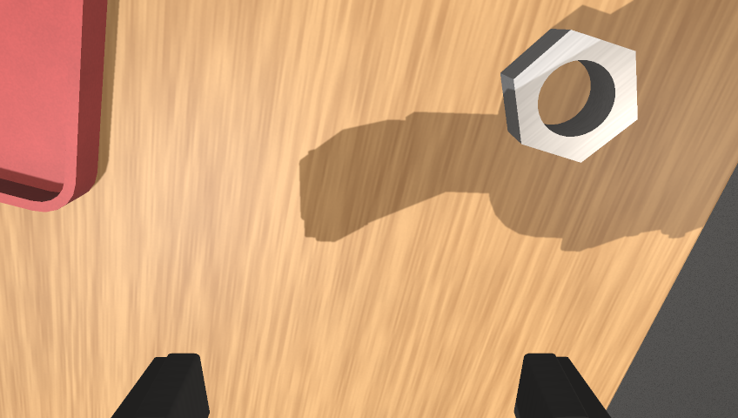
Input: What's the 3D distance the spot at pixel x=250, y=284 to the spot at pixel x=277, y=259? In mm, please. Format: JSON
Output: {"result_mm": 15}
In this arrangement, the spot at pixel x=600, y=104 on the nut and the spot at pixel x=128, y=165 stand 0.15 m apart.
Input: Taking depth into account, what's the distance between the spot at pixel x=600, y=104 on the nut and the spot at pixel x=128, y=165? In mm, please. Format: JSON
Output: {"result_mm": 150}
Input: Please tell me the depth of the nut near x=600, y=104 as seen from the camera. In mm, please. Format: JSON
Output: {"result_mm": 135}
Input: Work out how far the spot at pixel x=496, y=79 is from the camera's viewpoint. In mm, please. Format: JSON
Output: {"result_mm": 143}
